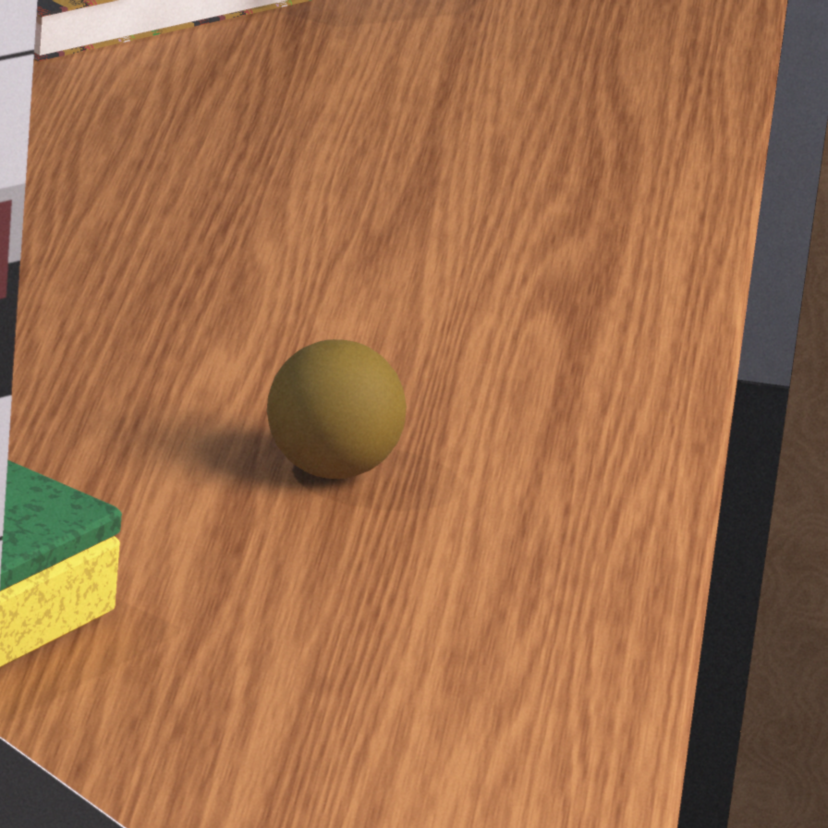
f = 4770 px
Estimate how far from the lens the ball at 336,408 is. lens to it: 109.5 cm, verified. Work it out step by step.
Distance from the camera ≈ 109.5 cm (given)
Answer: 109.5 cm
